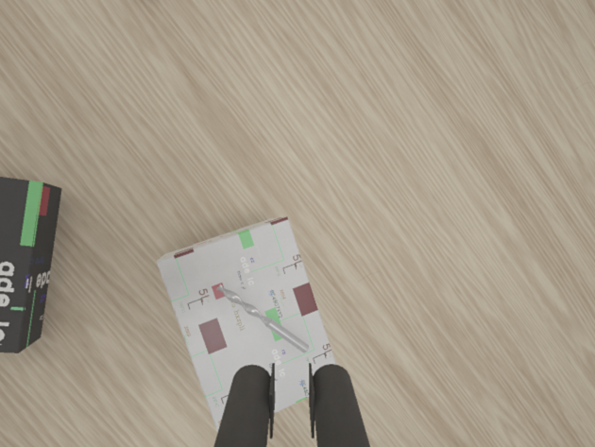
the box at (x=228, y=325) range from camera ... 25 cm
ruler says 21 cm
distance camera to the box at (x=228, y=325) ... 21 cm
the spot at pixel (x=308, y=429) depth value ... 28 cm
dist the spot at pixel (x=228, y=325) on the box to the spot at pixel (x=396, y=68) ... 22 cm
